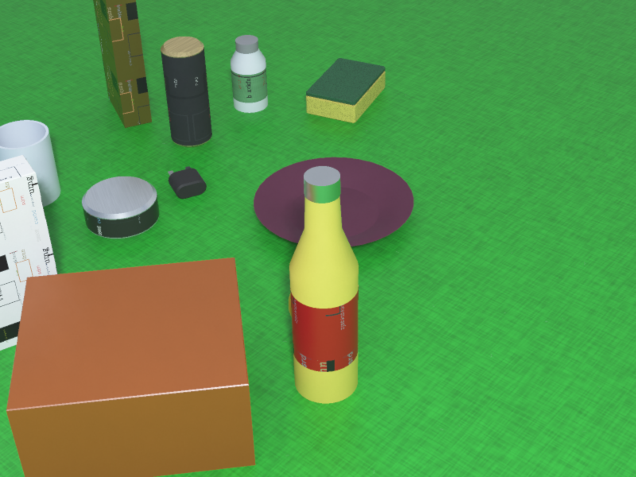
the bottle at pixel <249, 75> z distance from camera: 1361 millimetres
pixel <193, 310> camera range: 912 millimetres
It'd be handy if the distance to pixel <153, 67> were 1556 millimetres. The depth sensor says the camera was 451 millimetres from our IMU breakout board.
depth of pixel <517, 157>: 1289 millimetres
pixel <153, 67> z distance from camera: 1507 millimetres
